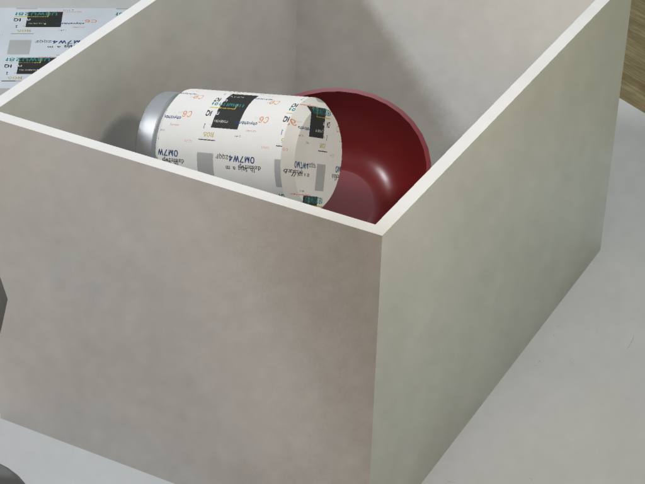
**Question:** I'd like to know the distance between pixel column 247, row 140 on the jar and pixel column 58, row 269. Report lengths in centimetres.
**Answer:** 13.5 cm.

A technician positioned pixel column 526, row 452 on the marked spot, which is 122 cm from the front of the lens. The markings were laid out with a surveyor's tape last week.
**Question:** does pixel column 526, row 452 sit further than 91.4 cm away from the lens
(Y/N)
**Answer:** Y.

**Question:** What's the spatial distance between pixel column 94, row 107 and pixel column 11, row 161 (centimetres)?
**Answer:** 11.3 cm.

